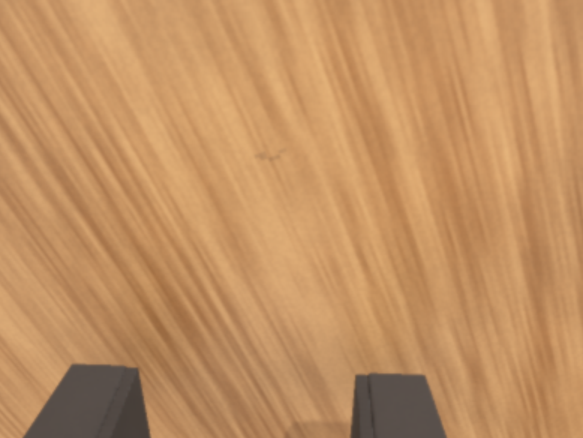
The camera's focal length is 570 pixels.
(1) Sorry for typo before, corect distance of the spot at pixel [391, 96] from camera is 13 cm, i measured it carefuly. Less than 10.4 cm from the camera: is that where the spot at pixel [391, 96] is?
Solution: no
